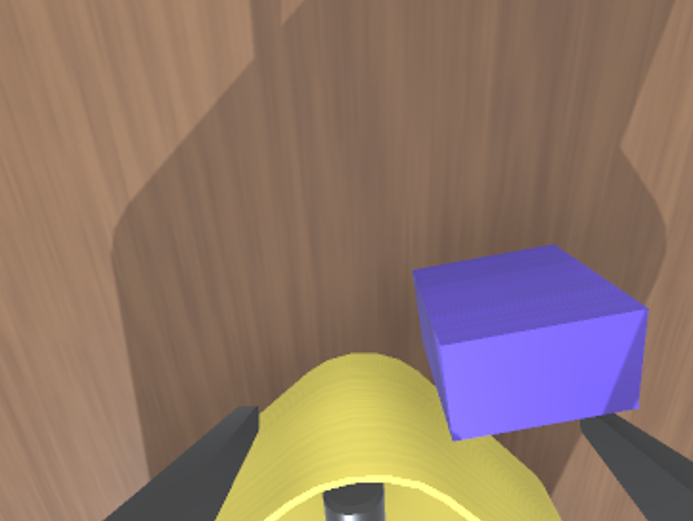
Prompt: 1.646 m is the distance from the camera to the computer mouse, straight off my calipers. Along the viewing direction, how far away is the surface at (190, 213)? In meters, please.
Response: 0.148

